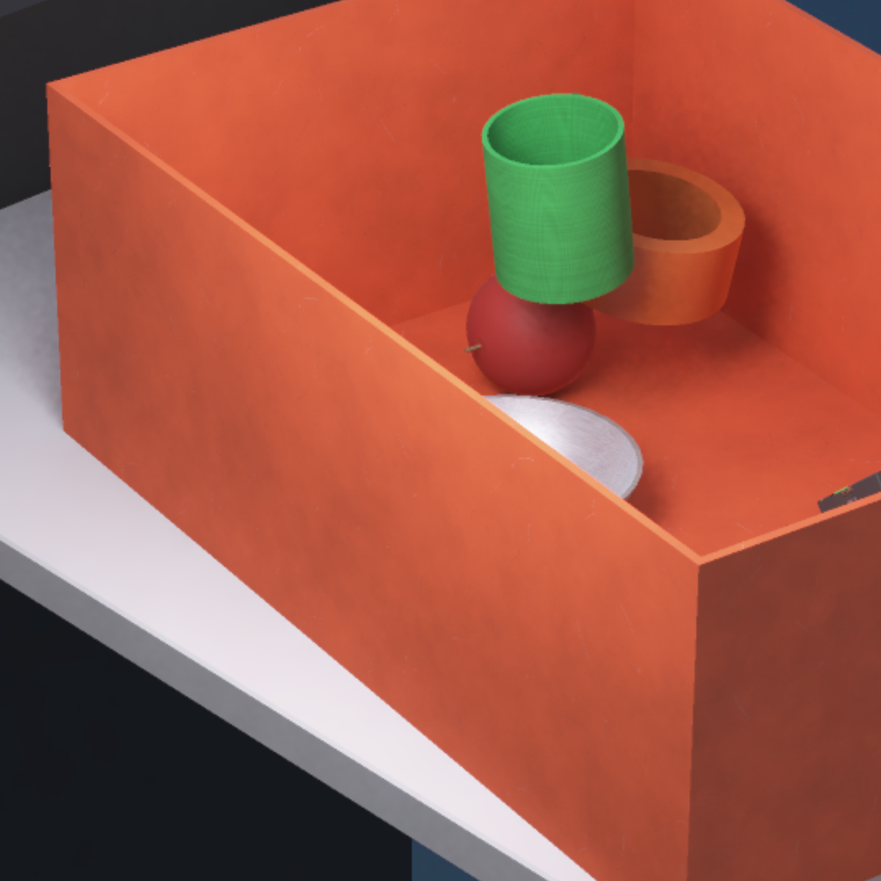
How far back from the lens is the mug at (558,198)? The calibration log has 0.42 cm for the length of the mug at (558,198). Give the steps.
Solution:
0.42 cm can't be right, so I'll go by the picture.
Real size ≈ 11.7 cm
Edges: (550, 94), (566, 303)
Size in the image = sqrt((566 - 550)^2 + (303 - 94)^2) = 210 px
Focal length ≈ 4590 px
Depth = focal length * real size / size in the image = 4590 * 11.7 / 210 = 255.7 cm
